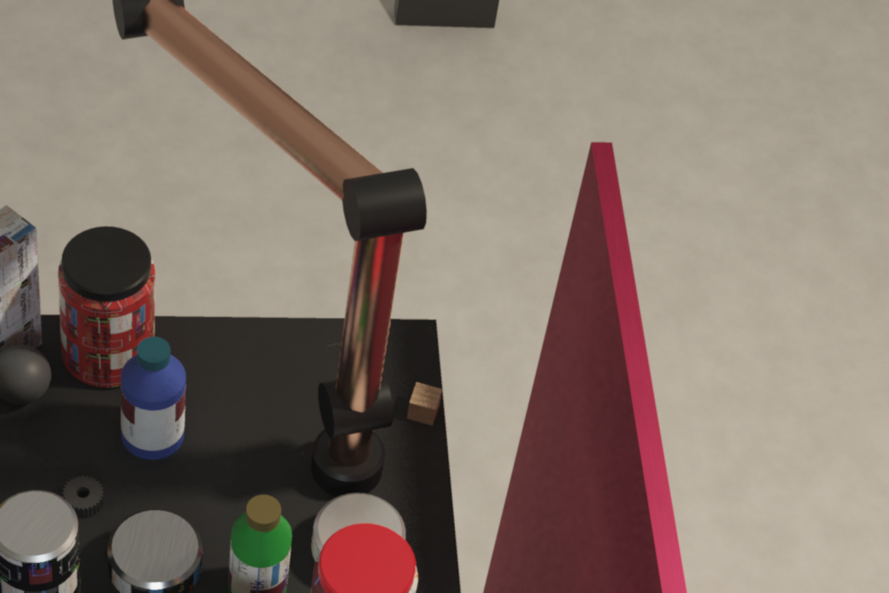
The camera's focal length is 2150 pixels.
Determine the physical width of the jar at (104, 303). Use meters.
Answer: For the jar at (104, 303), the width is 0.09 metres.
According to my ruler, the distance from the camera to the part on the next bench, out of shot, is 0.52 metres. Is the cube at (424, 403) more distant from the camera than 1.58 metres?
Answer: yes
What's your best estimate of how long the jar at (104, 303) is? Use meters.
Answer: The span of the jar at (104, 303) along its longest direction is 0.16 metres.
